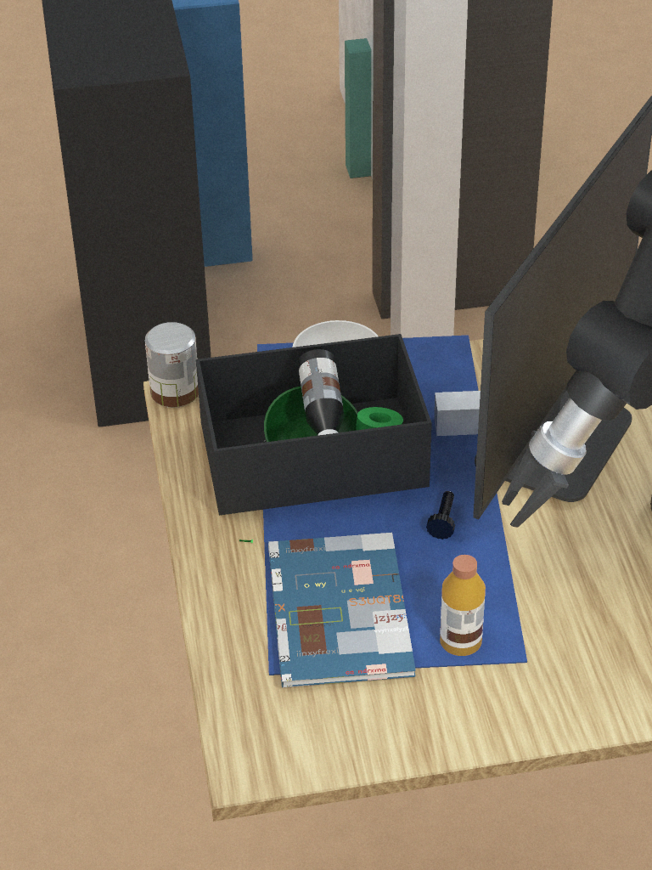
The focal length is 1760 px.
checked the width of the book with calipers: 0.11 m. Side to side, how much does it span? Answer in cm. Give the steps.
Physical span ≈ 11.0 cm (from the question)
So the width is 11.0 cm.
